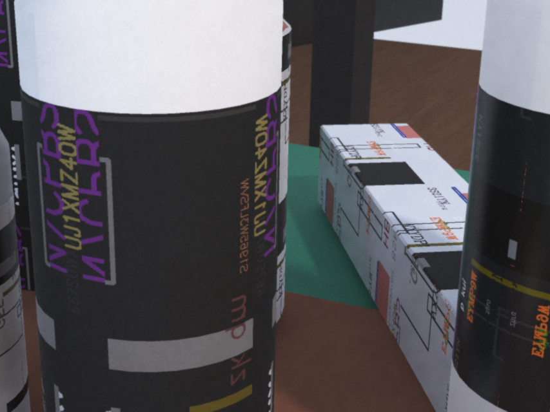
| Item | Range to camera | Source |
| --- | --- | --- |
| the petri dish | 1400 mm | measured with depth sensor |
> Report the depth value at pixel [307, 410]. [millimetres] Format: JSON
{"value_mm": 306}
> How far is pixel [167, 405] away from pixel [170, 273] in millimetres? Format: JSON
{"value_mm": 34}
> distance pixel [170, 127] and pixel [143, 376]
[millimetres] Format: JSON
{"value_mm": 61}
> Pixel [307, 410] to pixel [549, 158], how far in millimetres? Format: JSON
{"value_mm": 132}
